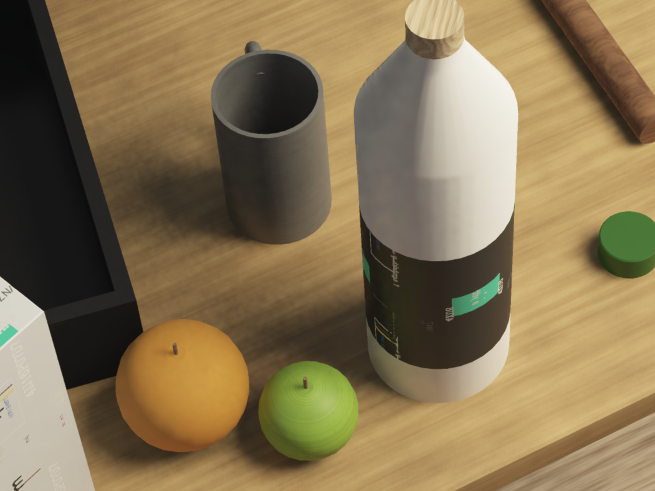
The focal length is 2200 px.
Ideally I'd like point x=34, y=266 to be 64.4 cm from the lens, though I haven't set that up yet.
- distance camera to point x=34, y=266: 140.9 cm
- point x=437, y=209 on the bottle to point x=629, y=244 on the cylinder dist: 24.2 cm
